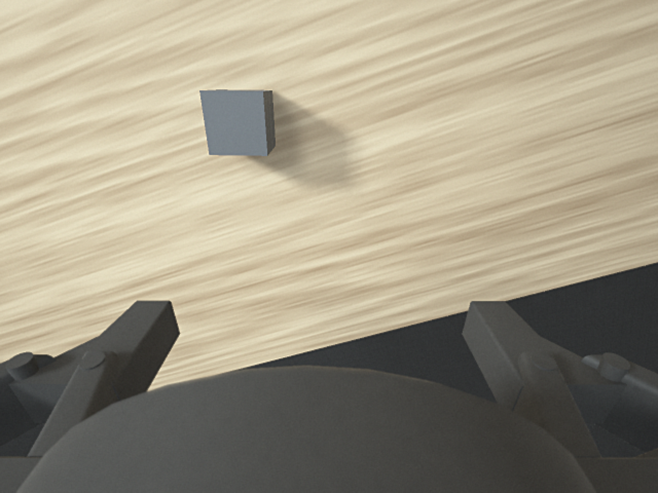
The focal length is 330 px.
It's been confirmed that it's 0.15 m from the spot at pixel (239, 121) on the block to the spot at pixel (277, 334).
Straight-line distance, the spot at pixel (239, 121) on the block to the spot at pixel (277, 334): 0.15 m.
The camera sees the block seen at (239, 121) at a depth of 0.145 m.
